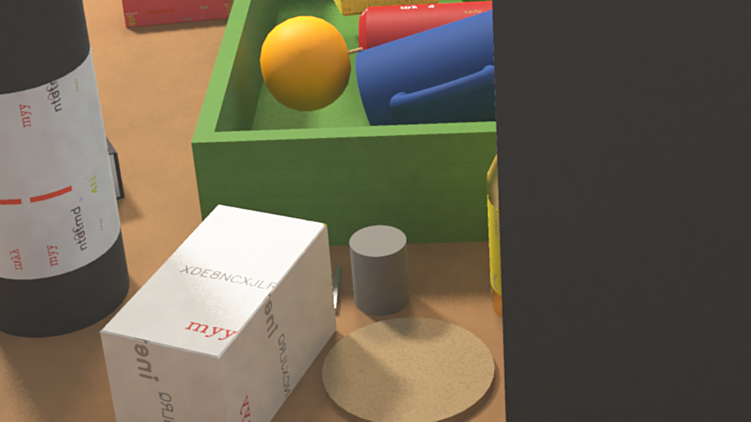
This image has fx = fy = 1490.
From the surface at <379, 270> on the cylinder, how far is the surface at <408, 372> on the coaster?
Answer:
64 millimetres
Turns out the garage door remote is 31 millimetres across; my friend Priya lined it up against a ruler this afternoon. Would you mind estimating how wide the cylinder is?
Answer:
31 millimetres
